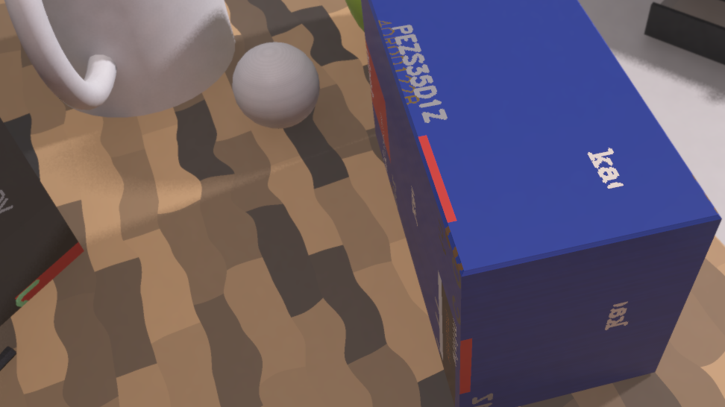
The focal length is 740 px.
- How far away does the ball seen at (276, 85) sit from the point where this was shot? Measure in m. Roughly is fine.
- 0.27 m
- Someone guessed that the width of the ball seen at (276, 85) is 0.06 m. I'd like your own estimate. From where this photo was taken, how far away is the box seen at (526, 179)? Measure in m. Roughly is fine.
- 0.17 m
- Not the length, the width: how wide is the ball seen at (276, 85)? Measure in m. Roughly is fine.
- 0.03 m
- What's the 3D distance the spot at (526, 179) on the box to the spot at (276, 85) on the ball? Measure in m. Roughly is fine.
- 0.13 m
